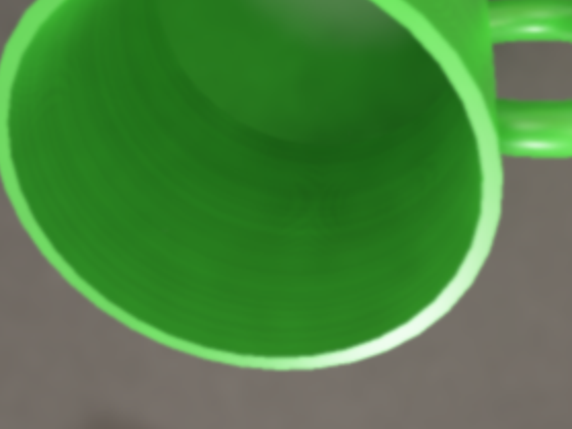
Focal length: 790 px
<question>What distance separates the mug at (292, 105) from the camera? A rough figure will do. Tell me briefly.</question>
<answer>Roughly 22 cm.</answer>
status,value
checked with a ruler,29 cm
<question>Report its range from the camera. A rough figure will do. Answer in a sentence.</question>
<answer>It's 29 cm away.</answer>
